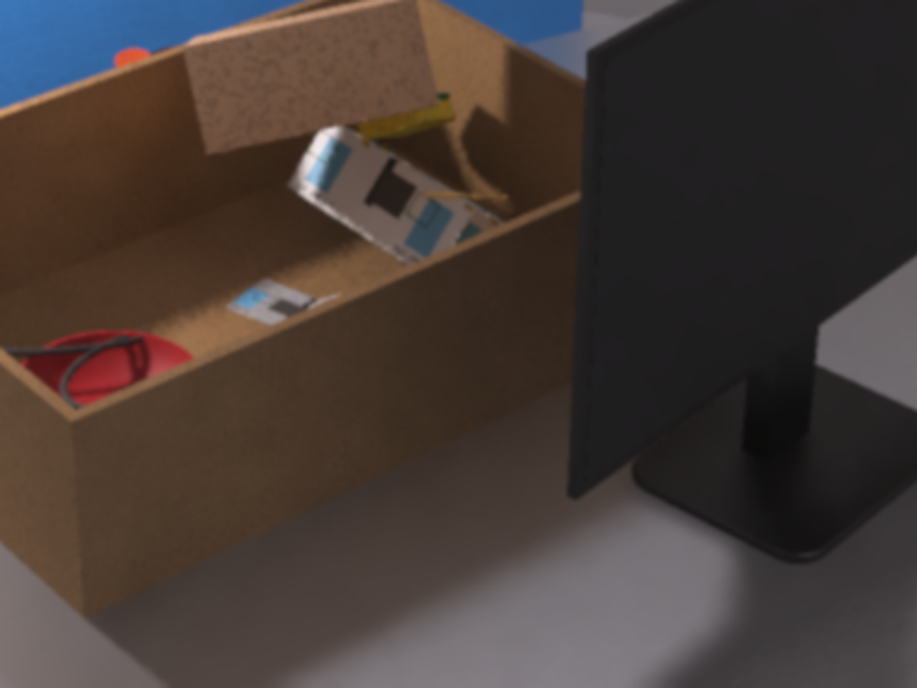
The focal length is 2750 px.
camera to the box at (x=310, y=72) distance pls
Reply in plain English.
Maybe 7.1 feet.
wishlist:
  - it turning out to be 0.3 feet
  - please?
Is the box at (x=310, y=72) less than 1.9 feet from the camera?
no
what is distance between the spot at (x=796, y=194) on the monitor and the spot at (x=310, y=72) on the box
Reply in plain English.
Around 1.4 feet, point to point.
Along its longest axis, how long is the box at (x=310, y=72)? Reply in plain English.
close to 0.6 feet
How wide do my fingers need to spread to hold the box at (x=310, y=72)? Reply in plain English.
Roughly 0.3 feet.
